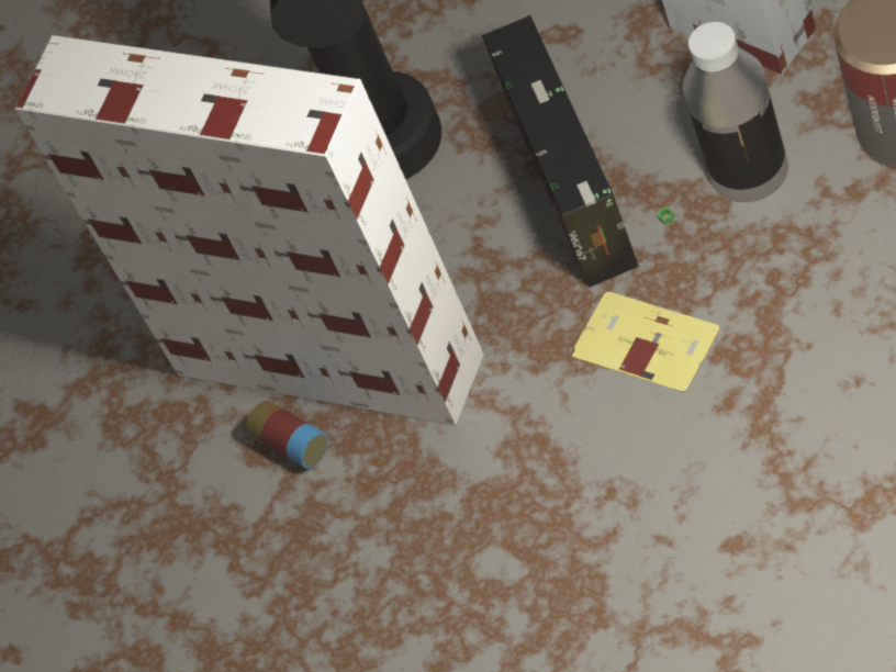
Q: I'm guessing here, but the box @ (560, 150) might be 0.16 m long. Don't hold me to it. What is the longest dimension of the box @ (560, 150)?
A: 0.19 m.
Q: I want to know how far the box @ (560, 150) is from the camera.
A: 1.99 m.
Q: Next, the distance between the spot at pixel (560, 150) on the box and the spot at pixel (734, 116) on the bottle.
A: 0.12 m.
